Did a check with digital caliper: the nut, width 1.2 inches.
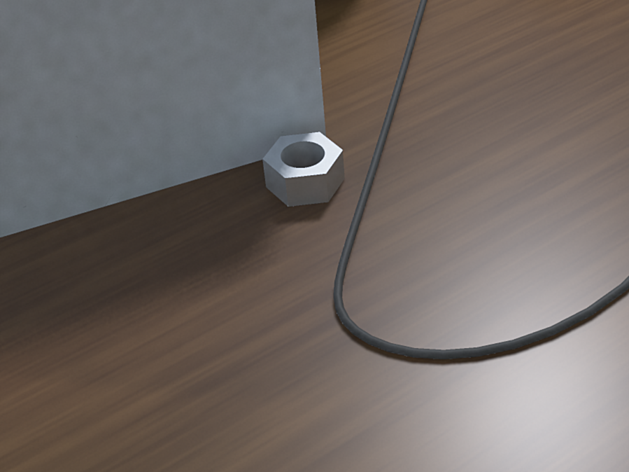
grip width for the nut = 1.2 inches.
